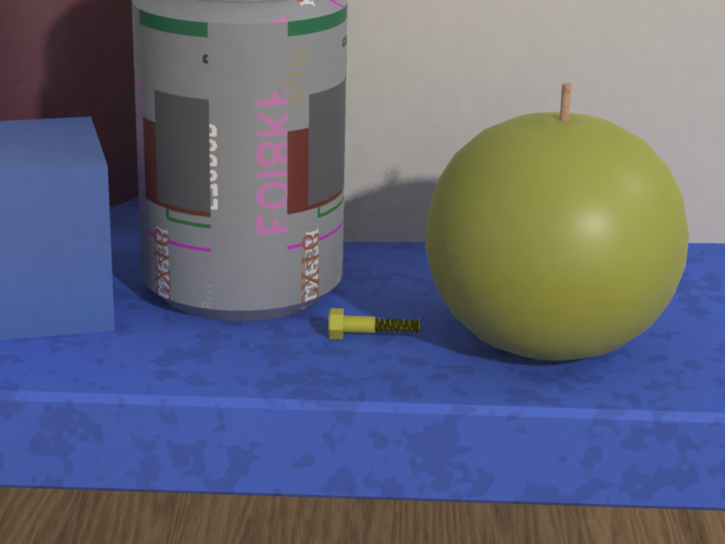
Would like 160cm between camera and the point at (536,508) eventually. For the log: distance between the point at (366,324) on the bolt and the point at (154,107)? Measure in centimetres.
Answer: About 8.8cm.
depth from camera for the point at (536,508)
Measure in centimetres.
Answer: It's about 198.4cm away.
